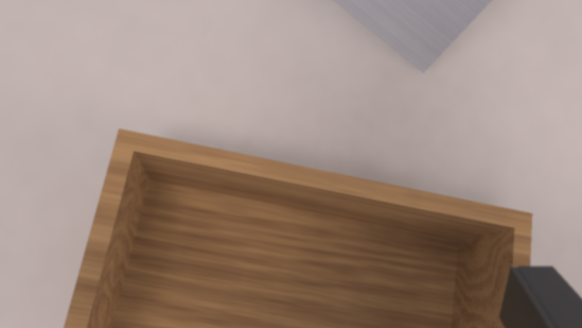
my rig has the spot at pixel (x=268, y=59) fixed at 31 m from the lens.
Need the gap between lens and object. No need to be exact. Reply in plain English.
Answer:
About 0.25 m, going by the photo. Is 31 m a typo?
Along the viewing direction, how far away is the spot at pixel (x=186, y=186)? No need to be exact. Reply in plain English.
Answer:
About 0.22 m from the camera.
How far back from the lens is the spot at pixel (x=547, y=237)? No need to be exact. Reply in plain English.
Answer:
Roughly 0.25 m.
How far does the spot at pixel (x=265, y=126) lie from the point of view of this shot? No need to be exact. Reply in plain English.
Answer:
Depth: 0.24 m.
